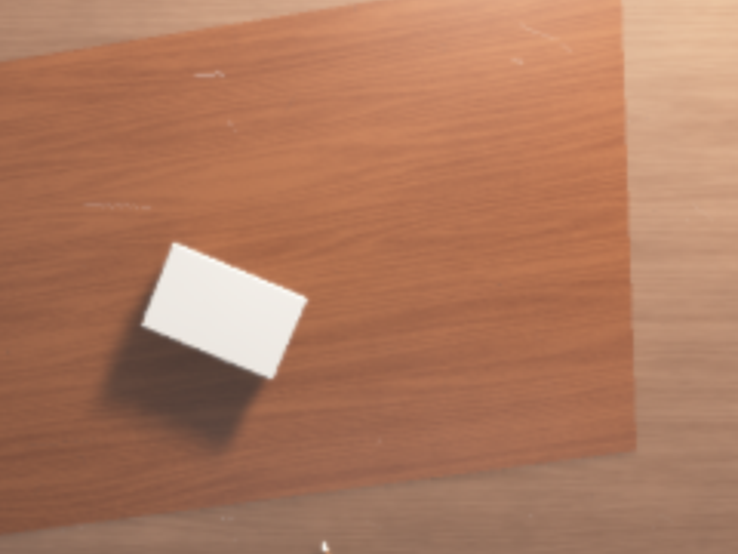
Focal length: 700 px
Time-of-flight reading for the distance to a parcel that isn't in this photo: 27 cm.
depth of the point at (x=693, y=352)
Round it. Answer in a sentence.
The z-distance from the camera to the point at (x=693, y=352) is 42 cm.
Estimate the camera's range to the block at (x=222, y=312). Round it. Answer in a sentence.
In camera coordinates, the block at (x=222, y=312) has a depth of 35 cm.
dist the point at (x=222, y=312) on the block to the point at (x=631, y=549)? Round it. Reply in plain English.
Straight-line distance, the point at (x=222, y=312) on the block to the point at (x=631, y=549): 27 cm.
